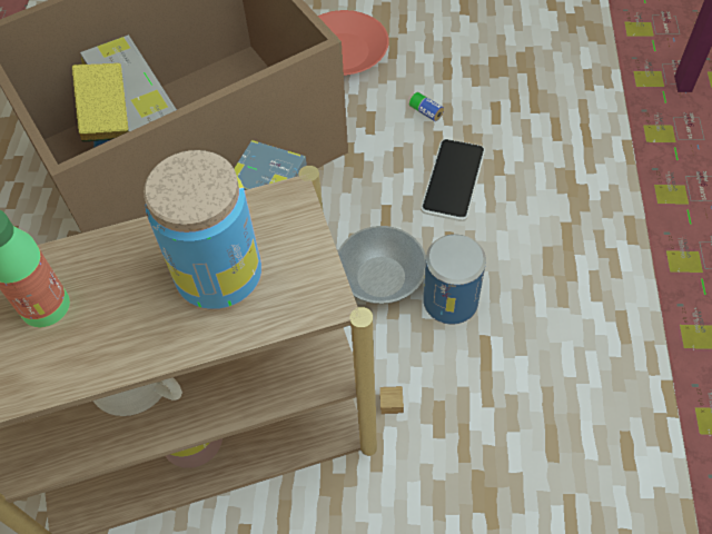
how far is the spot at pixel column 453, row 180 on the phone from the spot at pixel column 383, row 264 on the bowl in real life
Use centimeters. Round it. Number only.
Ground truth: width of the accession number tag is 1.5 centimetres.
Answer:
18
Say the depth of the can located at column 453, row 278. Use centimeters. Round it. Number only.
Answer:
100
